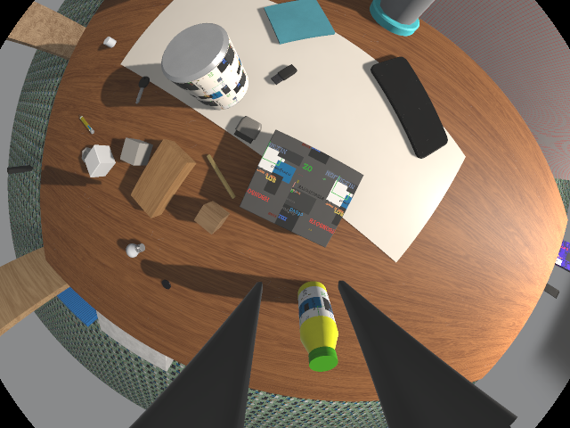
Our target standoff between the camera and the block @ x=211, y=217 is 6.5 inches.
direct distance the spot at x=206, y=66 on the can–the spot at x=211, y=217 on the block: 6.8 inches
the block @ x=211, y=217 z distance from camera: 9.7 inches
